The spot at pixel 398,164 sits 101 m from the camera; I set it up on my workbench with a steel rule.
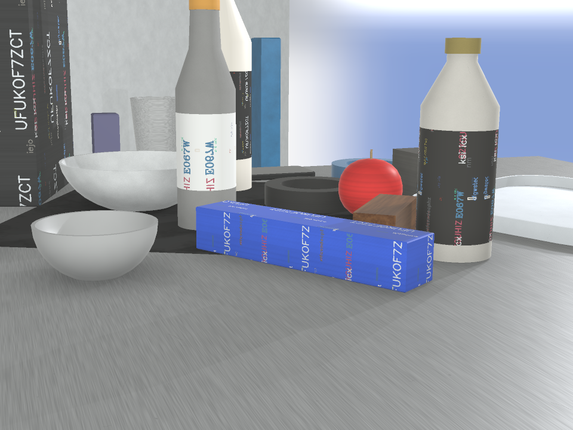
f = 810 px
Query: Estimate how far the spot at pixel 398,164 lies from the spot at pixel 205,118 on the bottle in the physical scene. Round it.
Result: Around 32 cm
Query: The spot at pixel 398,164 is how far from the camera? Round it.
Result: I think there's been a mix-up: it looks like 101 cm, not 101 m.
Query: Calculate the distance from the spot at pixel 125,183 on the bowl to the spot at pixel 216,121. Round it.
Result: Around 13 cm
